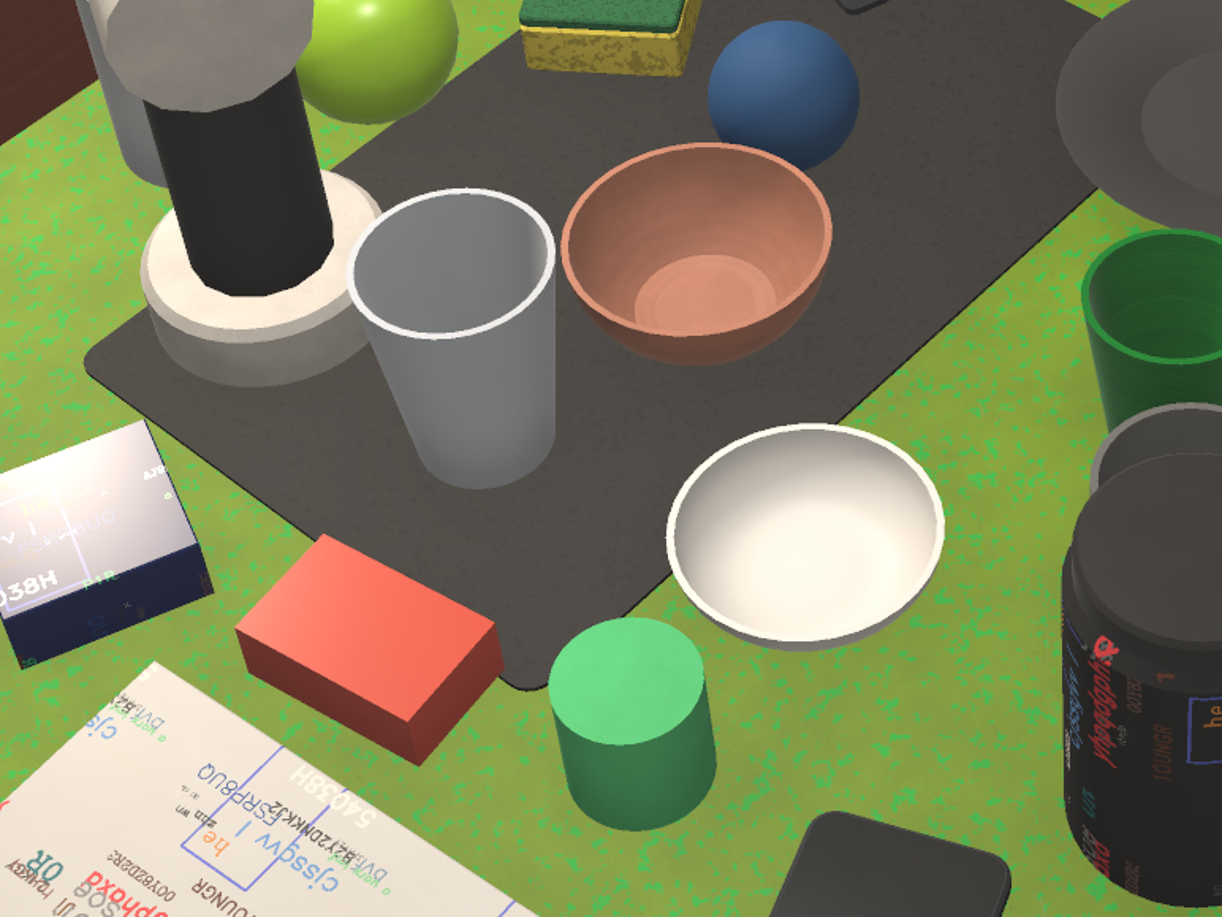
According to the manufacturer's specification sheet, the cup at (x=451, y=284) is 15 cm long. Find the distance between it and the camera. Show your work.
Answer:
Real span ≈ 15.0 cm (given)
Endpoints: (450, 189), (450, 483)
Span in pixels = 483 - 189 = 294 px
Focal length ≈ 3070 px
Depth = focal length × real span / span in pixels = 3070 × 15.0 / 294 = 156.6 cm
